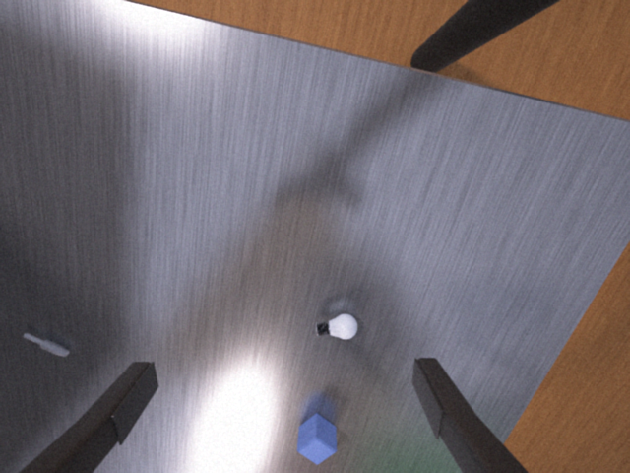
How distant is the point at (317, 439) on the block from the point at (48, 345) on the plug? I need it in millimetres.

About 268 millimetres.

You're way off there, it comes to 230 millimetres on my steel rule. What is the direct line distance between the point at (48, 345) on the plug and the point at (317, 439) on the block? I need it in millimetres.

That's given as 230 millimetres.

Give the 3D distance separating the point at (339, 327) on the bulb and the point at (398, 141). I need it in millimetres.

Straight line: 132 millimetres.

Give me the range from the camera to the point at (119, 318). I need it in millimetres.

The camera is 225 millimetres from the point at (119, 318).

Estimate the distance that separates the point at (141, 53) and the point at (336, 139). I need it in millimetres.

Straight line: 123 millimetres.

